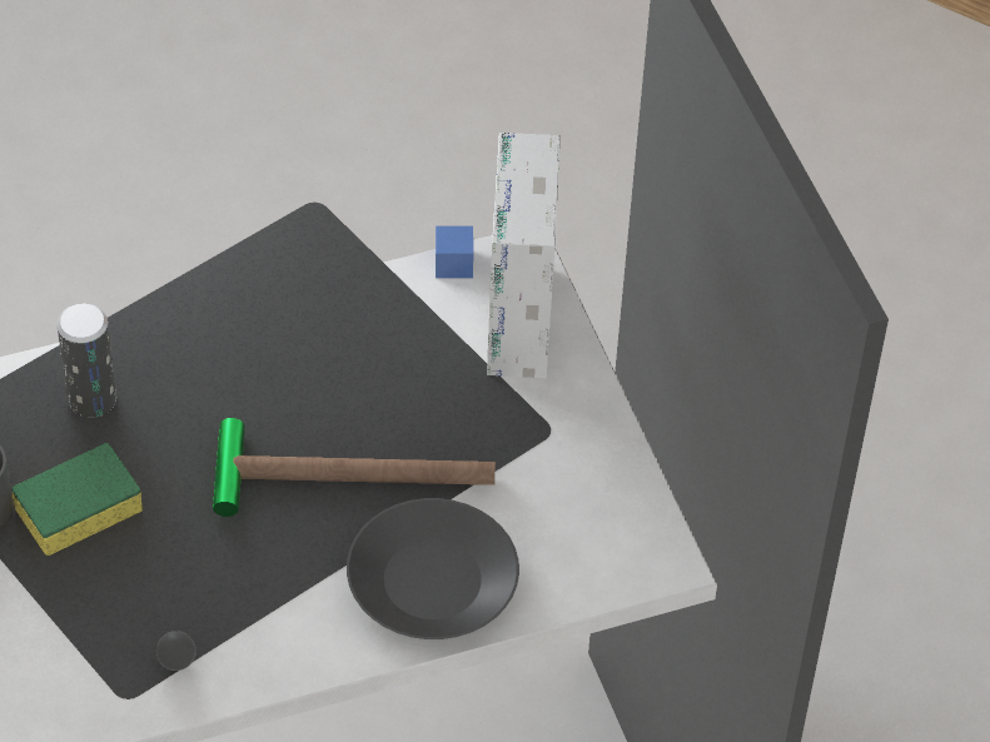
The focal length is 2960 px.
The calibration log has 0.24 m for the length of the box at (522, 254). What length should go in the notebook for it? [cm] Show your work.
Real span ≈ 24.0 cm (given)
So the length is 24.0 cm.
